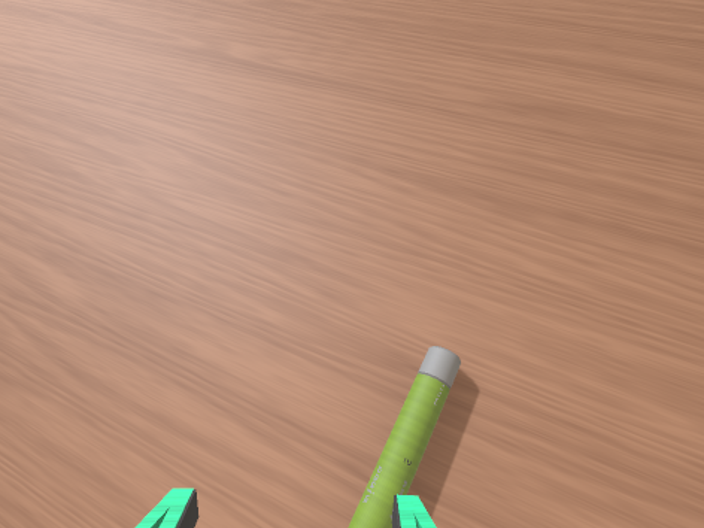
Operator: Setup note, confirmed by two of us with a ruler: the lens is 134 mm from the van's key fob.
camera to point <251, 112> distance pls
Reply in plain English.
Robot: About 285 mm from the camera.
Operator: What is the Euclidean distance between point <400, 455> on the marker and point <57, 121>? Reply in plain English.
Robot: Looks like 332 mm.
